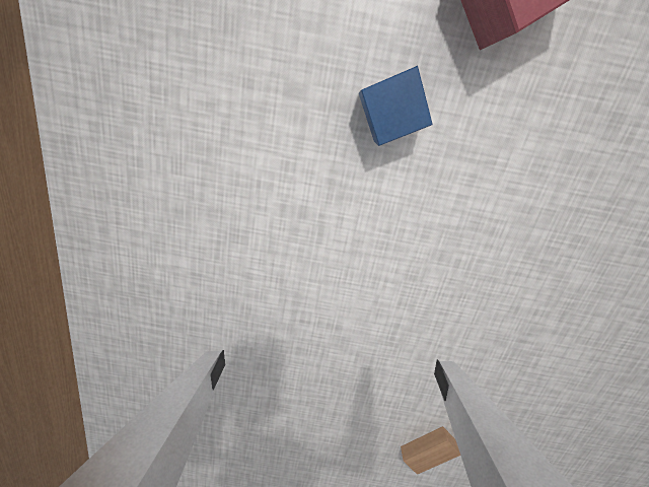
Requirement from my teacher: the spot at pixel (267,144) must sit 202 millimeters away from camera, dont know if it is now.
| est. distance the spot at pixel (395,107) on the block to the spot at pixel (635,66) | 169 millimeters. |
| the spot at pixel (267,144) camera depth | 247 millimeters. |
